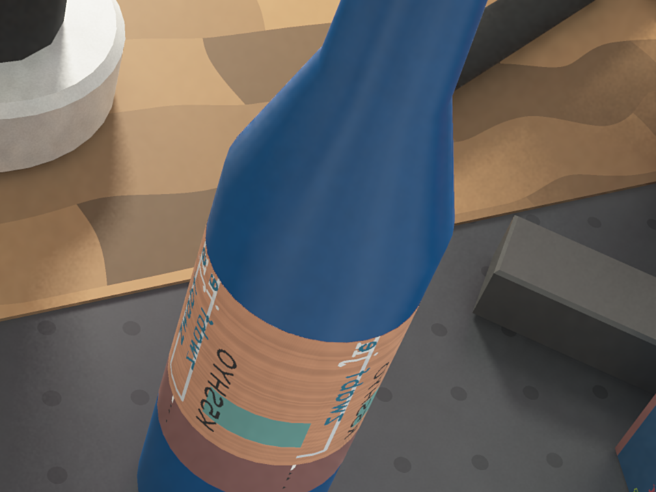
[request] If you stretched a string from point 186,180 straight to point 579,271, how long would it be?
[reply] It's about 15.5 cm.
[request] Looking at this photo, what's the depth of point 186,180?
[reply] 51.1 cm from the camera.
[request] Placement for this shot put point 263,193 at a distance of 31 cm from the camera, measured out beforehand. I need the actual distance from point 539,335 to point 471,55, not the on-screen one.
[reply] Straight line: 14.3 cm.
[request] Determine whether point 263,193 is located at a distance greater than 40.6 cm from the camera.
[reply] No
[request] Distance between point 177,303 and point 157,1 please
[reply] 17.2 cm
